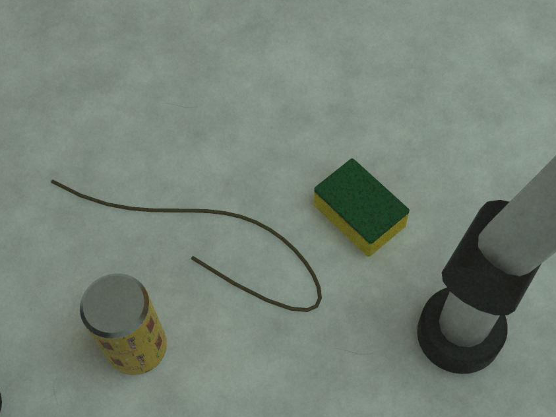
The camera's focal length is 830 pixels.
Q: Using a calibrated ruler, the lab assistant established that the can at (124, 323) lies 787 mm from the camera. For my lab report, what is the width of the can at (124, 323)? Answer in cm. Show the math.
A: Depth ≈ 78.7 cm (from the question)
Edges: (94, 339), (154, 309)
Size in pixels = √((154 − 94)² + (339 − 309)²) = 67 px
Actual size = depth × size in pixels / focal length = 78.7 × 67 / 830 = 6.4 cm
